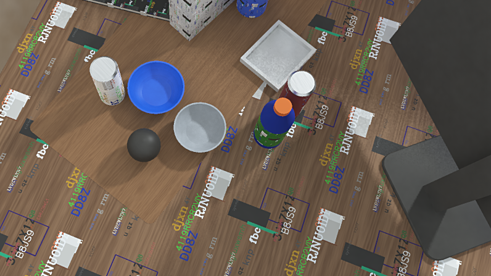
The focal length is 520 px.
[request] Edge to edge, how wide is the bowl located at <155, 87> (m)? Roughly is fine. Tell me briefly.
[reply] 0.12 m or so.
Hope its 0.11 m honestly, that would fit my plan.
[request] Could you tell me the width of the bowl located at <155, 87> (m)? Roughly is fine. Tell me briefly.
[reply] I'd put it at 0.12 m.
